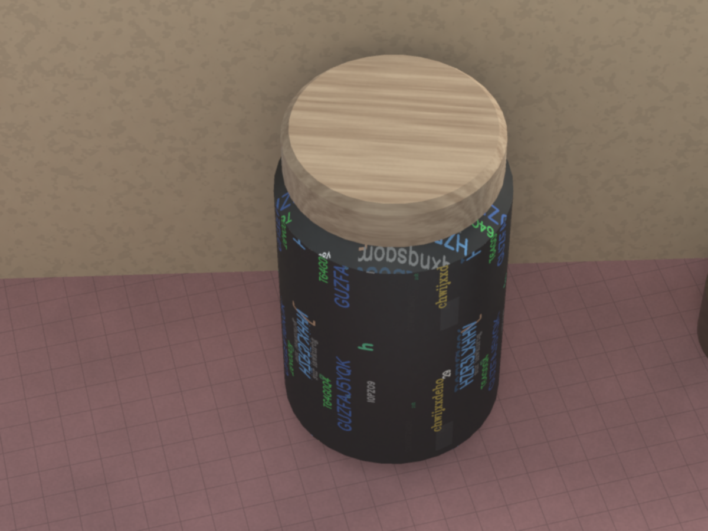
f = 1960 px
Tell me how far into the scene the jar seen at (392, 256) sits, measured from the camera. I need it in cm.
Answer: 47cm.
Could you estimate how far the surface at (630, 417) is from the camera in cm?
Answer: 54.6cm.
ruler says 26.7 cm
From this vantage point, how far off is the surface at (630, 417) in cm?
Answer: 26.7cm.
